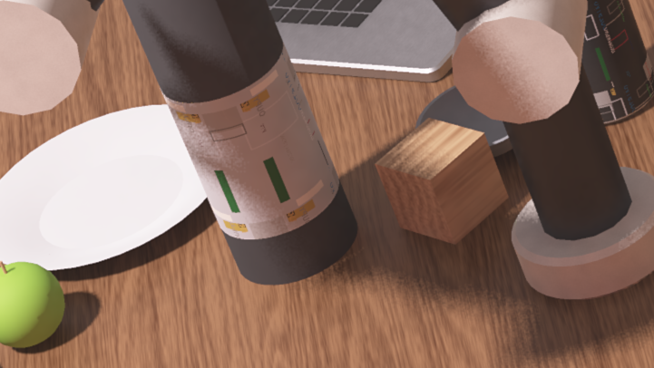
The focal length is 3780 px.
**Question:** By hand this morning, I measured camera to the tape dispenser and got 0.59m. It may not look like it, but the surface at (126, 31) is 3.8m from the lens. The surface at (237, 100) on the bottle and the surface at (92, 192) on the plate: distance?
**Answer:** Straight line: 0.37m.

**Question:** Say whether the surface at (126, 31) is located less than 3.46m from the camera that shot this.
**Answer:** No.

